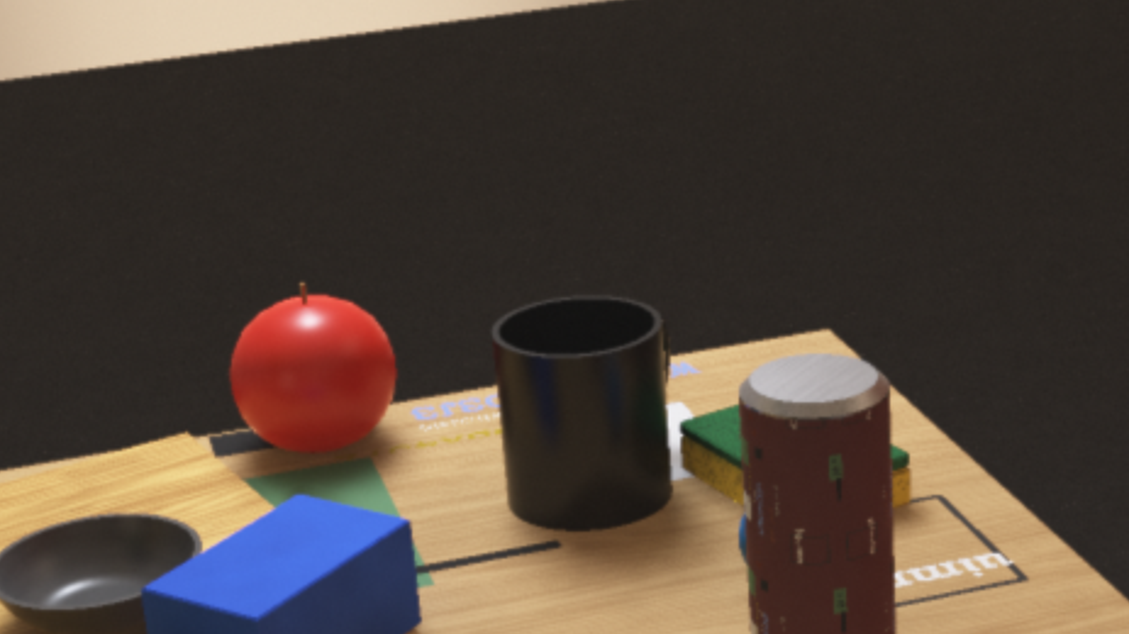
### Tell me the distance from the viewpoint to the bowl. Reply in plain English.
Estimated at 1016 millimetres.

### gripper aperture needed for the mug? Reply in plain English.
Looks like 72 millimetres.

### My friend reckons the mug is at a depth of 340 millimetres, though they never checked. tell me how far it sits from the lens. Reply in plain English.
The mug sits about 1019 millimetres away.

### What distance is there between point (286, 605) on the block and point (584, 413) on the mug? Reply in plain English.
That's roughly 181 millimetres.

